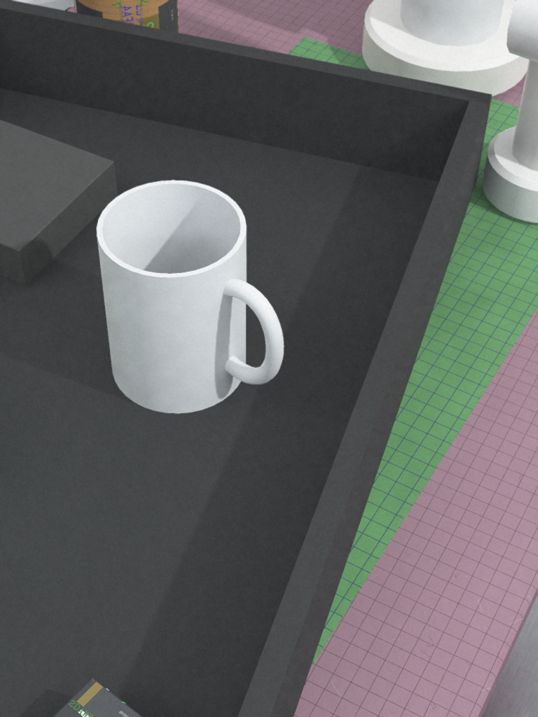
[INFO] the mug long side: 0.134 m
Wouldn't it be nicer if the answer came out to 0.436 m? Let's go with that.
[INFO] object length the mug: 0.134 m
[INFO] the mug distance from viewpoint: 0.661 m
